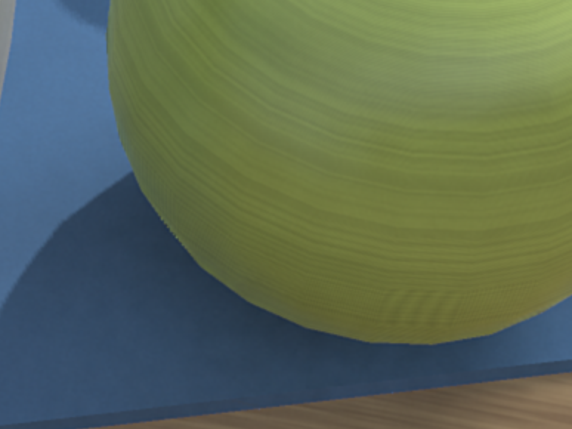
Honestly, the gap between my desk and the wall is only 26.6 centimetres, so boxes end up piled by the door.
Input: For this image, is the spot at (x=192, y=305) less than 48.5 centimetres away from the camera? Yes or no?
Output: No
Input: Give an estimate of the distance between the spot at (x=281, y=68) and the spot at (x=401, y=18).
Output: 1.7 centimetres
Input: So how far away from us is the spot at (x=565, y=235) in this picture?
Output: 55.7 centimetres
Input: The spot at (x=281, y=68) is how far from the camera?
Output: 54.4 centimetres
